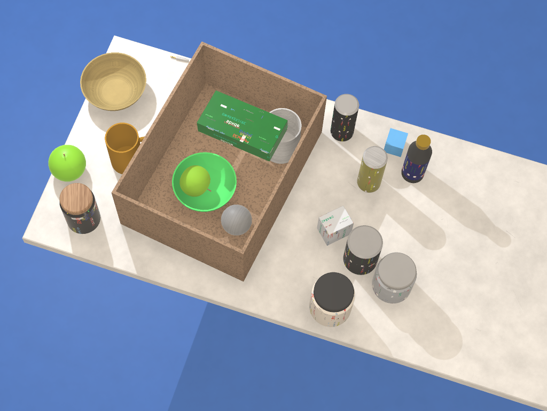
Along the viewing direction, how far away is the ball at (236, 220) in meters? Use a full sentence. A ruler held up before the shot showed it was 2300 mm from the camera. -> In camera coordinates, the ball at (236, 220) has a depth of 2.3 meters.
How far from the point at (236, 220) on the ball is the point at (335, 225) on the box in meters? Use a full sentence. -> In the real scene, the point at (335, 225) on the box and the point at (236, 220) on the ball are separated by 0.22 meters, point to point.
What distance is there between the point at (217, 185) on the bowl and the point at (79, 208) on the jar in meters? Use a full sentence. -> Taking depth into account, the point at (217, 185) on the bowl and the point at (79, 208) on the jar are 0.33 meters apart.
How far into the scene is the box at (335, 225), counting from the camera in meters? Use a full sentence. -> The box at (335, 225) is at a depth of 2.3 meters.
